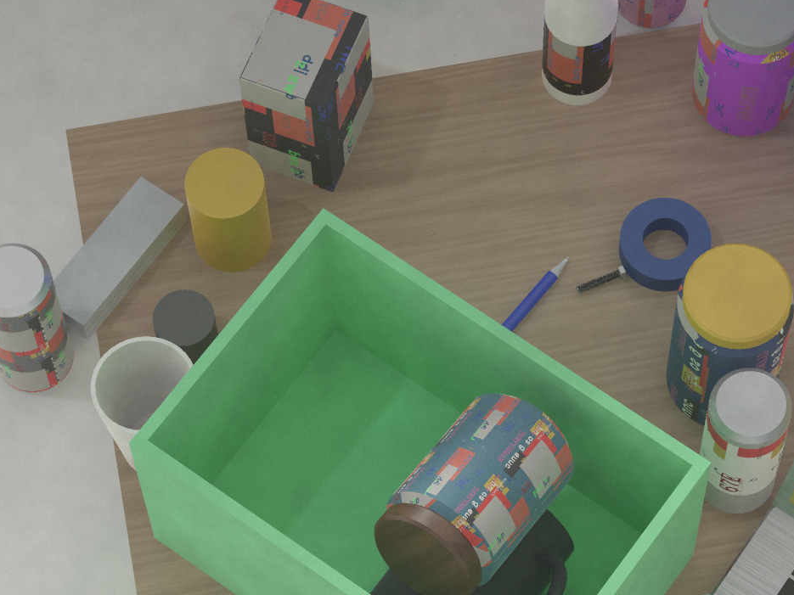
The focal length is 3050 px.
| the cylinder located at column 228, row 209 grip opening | 5 cm. |
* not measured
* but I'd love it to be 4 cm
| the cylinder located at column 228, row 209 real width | 5 cm. |
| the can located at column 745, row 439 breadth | 5 cm. |
